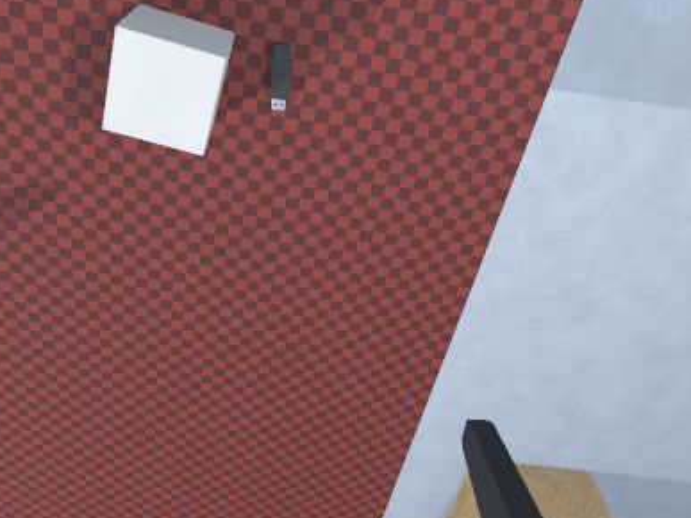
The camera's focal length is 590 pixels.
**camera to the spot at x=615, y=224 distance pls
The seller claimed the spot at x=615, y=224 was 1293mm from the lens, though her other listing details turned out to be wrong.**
1150mm

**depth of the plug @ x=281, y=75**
332mm

